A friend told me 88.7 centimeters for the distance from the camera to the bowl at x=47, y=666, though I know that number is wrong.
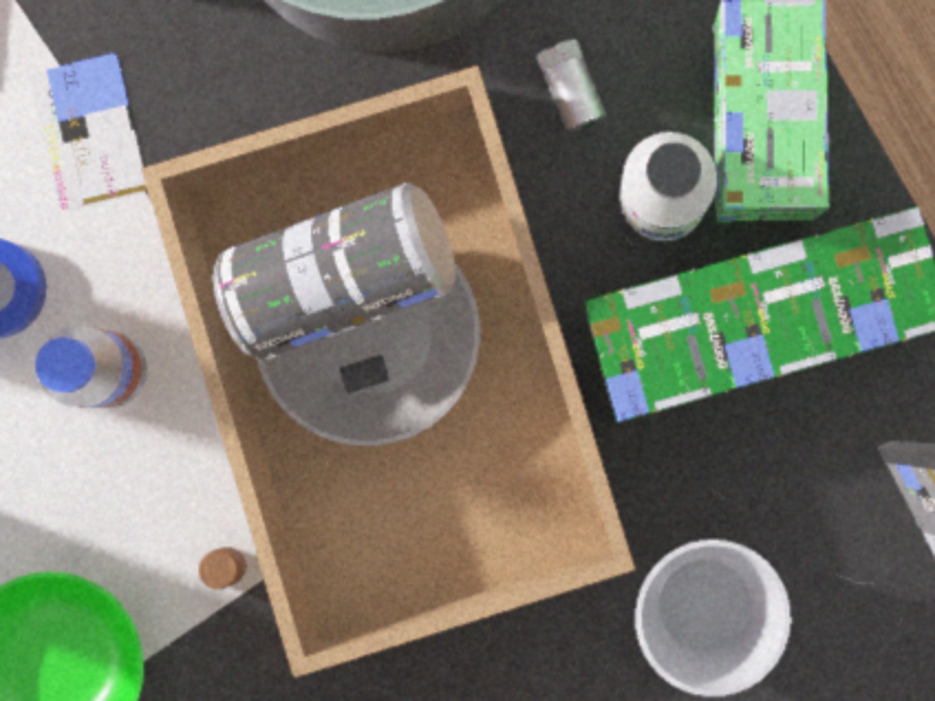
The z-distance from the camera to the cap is 116.5 centimeters.
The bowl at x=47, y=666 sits 116.9 centimeters from the camera.
